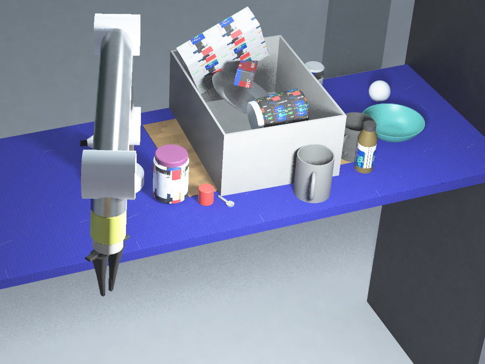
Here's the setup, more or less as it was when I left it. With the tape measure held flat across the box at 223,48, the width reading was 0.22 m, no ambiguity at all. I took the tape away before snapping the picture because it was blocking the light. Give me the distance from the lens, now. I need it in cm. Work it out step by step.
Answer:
Actual span ≈ 22.0 cm (your figure)
Endpoints: (187, 71), (260, 29)
Span in pixels = √((260 − 187)² + (71 − 29)²) = 84 px
Focal length ≈ 1120 px
Depth = focal length × actual span / span in pixels = 1120 × 22.0 / 84 = 293.3 cm
